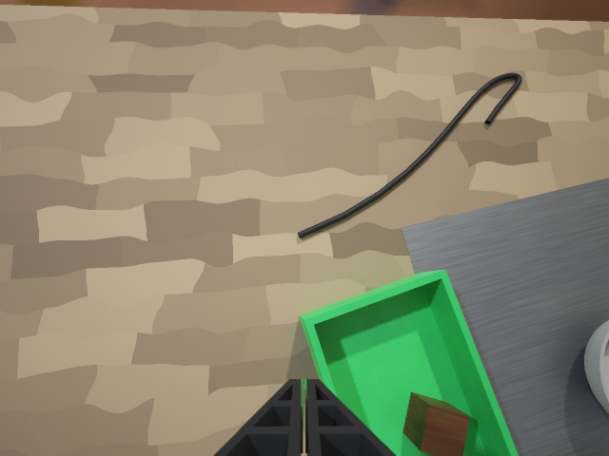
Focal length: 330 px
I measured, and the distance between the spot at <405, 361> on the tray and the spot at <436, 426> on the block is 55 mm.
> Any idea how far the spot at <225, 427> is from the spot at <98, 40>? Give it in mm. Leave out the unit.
389
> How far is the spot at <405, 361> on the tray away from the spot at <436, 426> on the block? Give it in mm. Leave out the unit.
55
